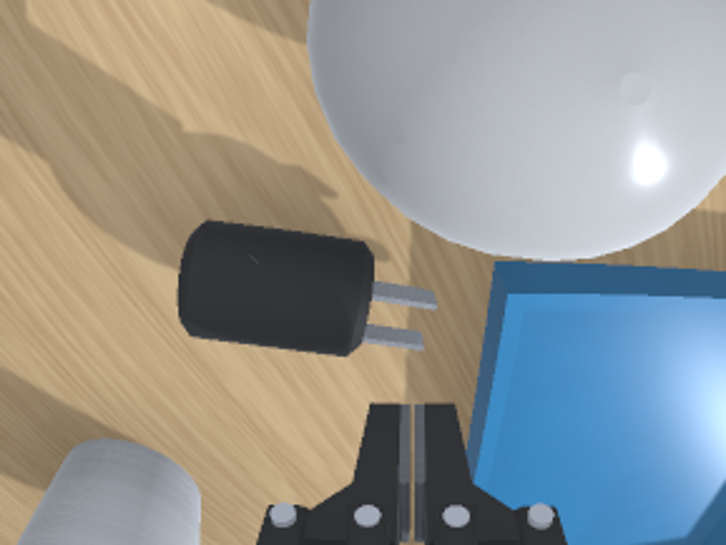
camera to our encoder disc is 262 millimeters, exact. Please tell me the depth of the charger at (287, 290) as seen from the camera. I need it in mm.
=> 120 millimeters.
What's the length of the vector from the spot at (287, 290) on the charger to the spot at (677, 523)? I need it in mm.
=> 233 millimeters.
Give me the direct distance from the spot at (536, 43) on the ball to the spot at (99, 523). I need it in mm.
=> 173 millimeters.
